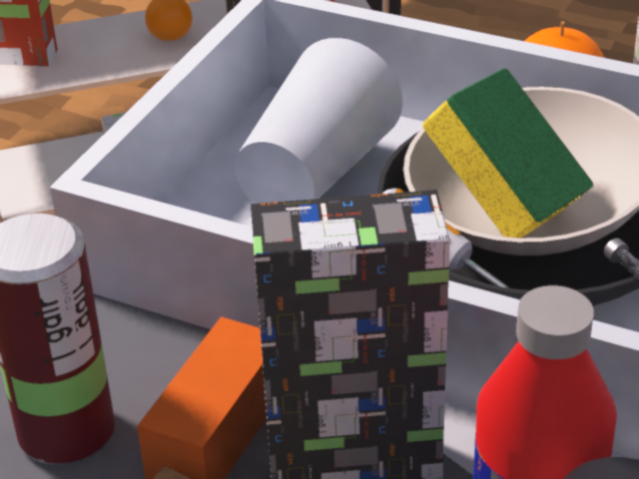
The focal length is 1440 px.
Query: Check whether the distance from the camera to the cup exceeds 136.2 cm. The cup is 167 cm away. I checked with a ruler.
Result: Yep.
